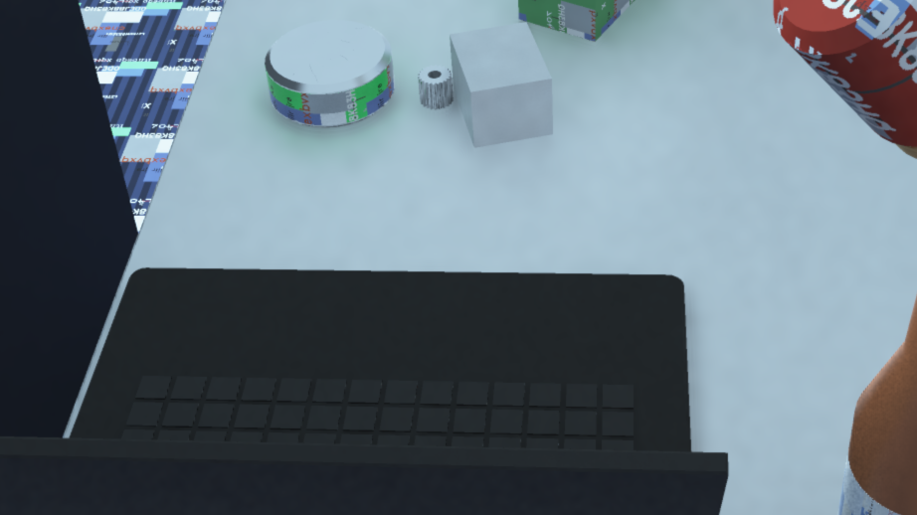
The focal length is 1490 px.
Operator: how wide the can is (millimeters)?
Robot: 83
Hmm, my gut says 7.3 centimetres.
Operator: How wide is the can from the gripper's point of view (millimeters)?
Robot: 83
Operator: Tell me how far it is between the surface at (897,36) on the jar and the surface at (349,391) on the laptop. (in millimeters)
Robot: 382
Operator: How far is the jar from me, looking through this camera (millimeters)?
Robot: 521
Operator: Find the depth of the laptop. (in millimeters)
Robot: 789
